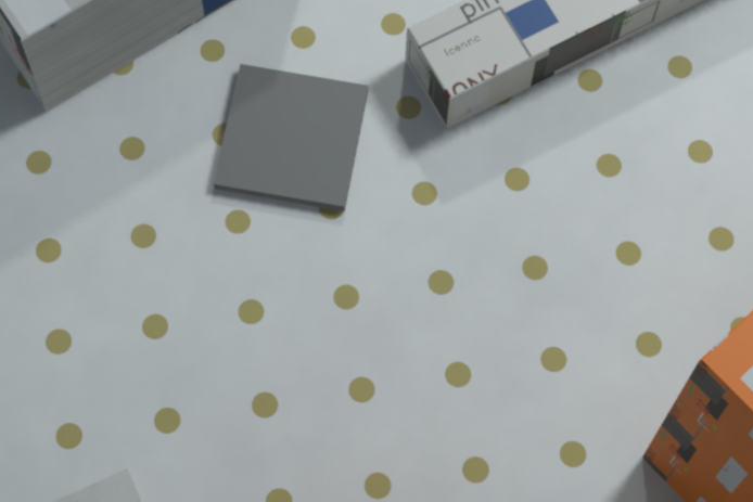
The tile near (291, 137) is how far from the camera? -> 103.7 cm or so.
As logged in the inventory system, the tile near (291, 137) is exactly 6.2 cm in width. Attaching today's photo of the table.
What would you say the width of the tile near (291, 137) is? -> You said it's 6.2 cm.
